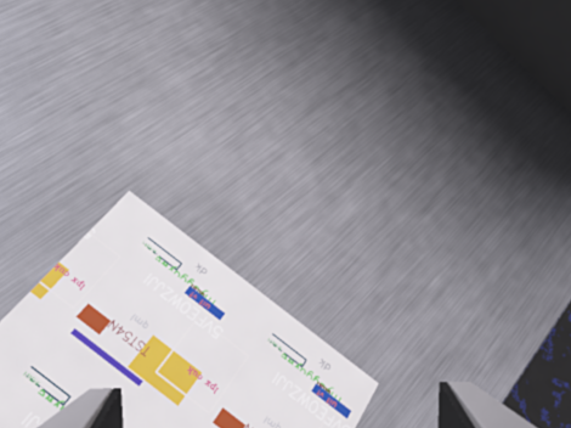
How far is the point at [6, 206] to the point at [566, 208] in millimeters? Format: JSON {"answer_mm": 444}
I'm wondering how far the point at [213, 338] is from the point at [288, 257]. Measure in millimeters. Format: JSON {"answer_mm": 78}
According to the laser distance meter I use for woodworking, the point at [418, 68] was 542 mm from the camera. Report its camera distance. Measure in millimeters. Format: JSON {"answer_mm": 542}
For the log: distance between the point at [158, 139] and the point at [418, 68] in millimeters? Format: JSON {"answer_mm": 248}
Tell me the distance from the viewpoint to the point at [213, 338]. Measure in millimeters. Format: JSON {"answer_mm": 387}
